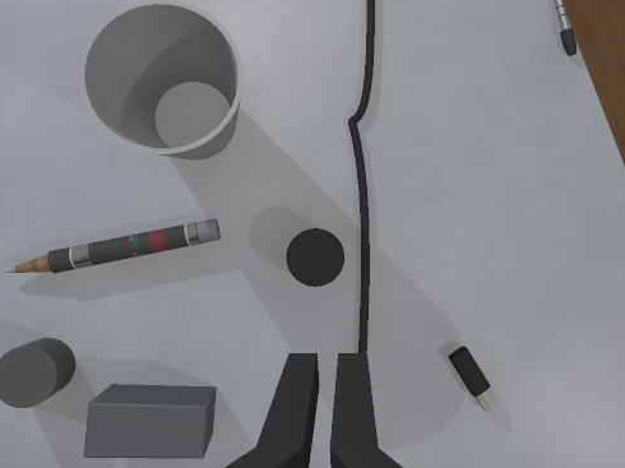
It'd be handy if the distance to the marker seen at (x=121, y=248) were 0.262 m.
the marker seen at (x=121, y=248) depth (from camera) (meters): 0.383
